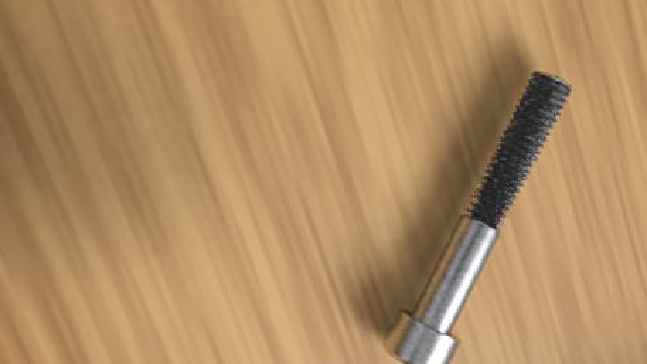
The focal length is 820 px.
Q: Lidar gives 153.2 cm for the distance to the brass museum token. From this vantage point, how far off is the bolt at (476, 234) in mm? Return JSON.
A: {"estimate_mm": 142}
